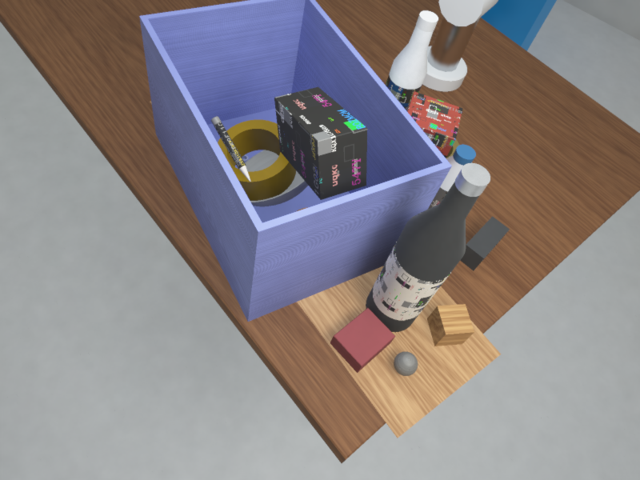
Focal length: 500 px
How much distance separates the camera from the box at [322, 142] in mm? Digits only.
555
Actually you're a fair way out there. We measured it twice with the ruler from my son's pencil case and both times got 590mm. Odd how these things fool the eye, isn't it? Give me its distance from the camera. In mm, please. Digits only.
590
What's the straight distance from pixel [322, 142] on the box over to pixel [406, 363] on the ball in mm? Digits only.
334
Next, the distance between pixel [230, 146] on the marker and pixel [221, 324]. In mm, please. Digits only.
1082
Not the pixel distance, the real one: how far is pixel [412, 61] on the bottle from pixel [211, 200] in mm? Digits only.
440
